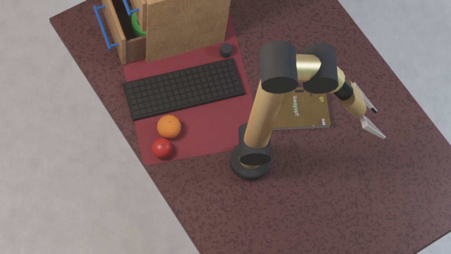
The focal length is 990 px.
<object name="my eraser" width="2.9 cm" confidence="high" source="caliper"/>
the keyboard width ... 13 cm.
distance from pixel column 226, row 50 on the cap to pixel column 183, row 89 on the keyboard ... 19 cm.
